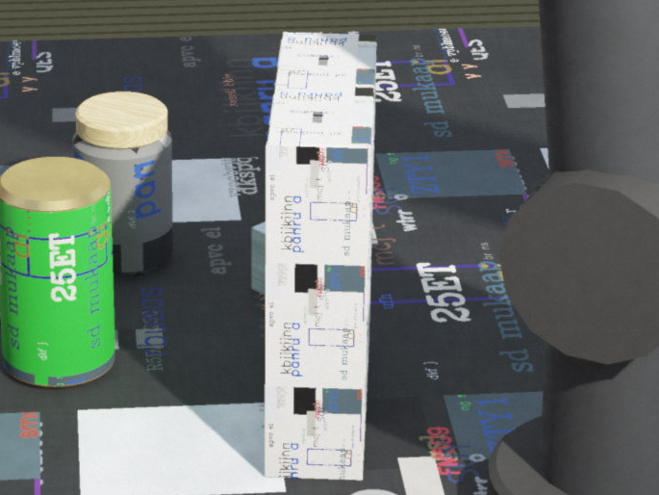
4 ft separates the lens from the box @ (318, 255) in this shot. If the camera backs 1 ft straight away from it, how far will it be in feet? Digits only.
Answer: 5
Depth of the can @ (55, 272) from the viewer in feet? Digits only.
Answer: 4
